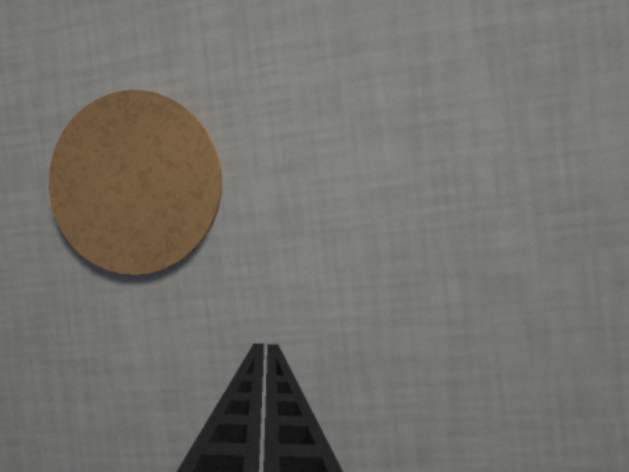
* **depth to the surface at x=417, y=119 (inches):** 5.7
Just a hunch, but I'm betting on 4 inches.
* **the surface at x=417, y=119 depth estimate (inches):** 5.7
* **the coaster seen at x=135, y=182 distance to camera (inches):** 5.6
